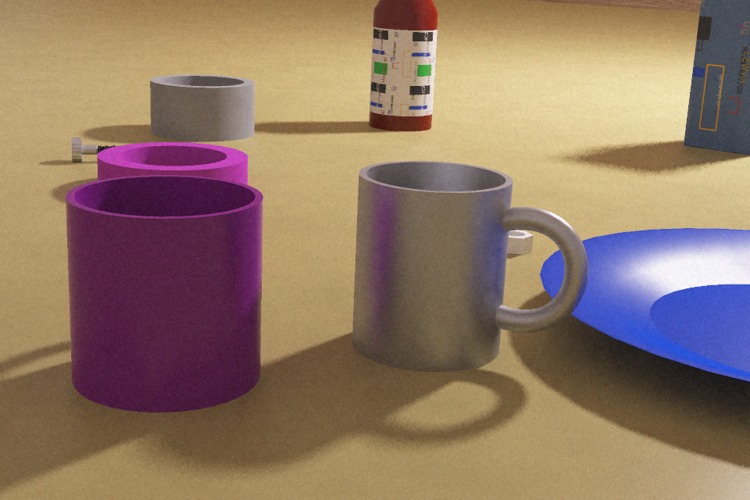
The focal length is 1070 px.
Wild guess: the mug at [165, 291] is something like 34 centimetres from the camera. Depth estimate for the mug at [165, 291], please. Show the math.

Real size ≈ 7.3 cm
Opposite edges: (69, 293), (261, 293)
Apparent size = 261 - 69 = 192 px
Depth = focal length · real size / apparent size = 1070 · 7.3 / 192 = 40.7 cm
